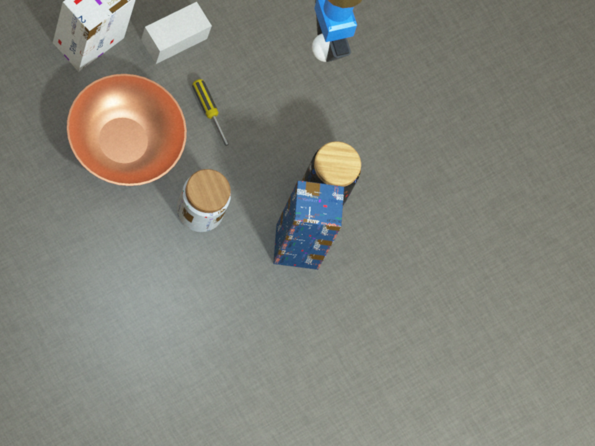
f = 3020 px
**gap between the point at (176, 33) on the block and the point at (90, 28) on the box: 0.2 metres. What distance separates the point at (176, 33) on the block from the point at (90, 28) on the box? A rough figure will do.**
0.2 metres.

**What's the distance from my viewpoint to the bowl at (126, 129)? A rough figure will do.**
5 metres.

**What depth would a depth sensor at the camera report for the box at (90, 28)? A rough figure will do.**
4.9 metres.

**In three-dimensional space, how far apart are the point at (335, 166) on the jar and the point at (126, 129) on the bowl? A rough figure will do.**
0.4 metres.

